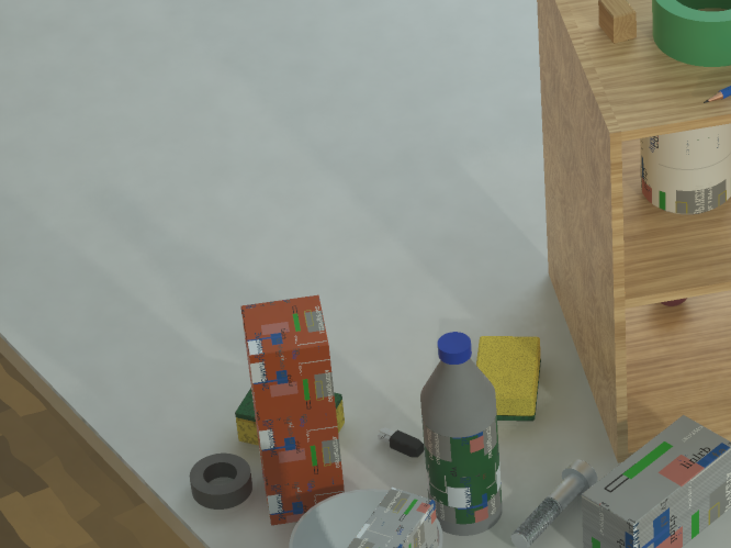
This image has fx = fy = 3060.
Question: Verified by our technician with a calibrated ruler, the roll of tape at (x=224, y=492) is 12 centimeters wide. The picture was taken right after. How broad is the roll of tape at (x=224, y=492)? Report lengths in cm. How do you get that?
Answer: Actual size ≈ 12.0 cm (from the question)
No estimate is needed, so the answer is 12.0 cm.
